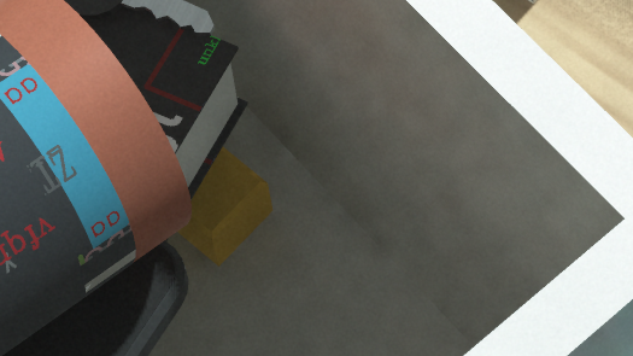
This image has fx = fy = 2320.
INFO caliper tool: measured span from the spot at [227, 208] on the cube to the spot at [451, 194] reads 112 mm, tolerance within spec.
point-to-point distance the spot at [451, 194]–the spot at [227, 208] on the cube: 112 mm
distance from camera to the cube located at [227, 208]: 743 mm
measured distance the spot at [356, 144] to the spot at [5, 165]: 163 mm
